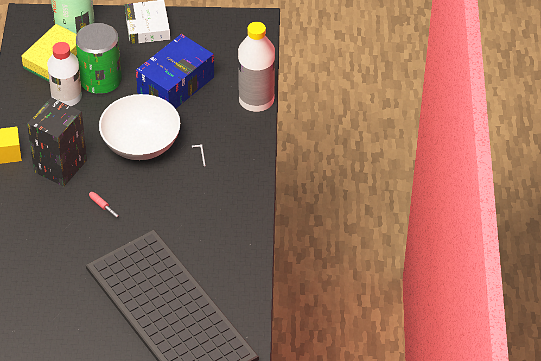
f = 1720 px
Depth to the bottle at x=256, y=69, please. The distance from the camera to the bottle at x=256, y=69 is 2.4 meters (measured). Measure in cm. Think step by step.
Distance from the camera = 240.0 cm (given)
No estimate is needed, so the answer is 240.0 cm.
